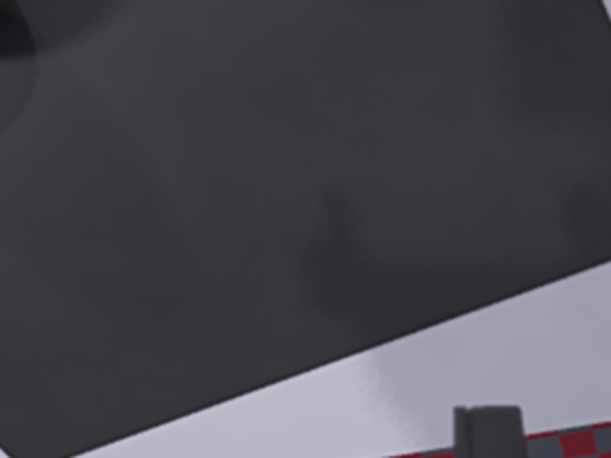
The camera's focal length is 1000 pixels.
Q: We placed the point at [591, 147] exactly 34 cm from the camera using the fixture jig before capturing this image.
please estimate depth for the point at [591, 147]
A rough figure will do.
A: 34 cm
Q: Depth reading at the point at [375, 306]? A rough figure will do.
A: Approximately 39 cm
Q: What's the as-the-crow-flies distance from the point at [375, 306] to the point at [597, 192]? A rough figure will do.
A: Approximately 10 cm
